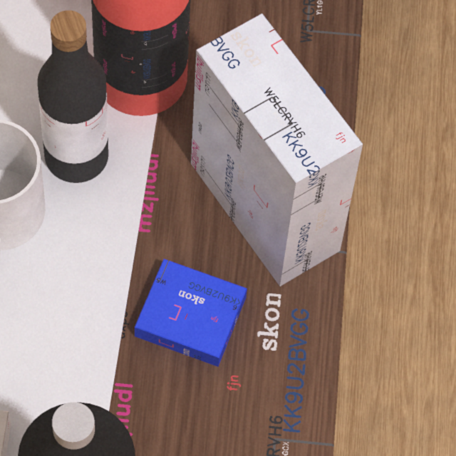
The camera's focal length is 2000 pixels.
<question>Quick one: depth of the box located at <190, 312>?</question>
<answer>177cm</answer>
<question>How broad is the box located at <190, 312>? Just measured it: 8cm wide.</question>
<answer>8cm</answer>
